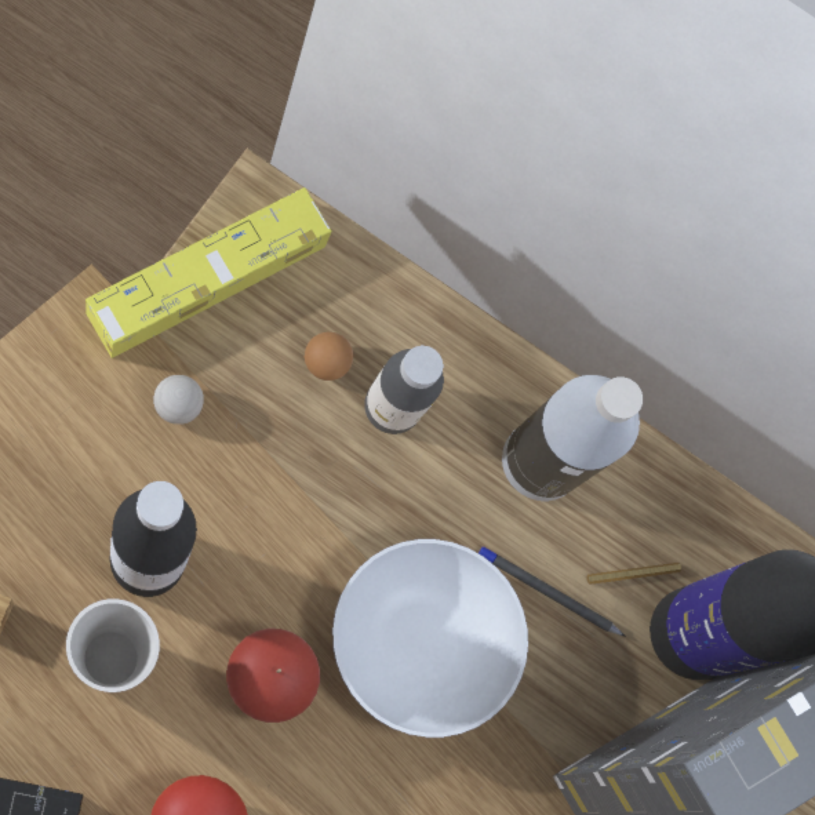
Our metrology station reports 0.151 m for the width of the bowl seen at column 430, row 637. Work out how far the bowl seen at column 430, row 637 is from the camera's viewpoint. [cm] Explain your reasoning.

Actual size ≈ 15.1 cm, as given
Opposite edges: (334, 637), (527, 637)
Size in pixels = 527 − 334 = 193 px
Focal length ≈ 1600 px
Distance from the camera = focal length × actual size / size in pixels = 1600 × 15.1 / 193 = 125.2 cm
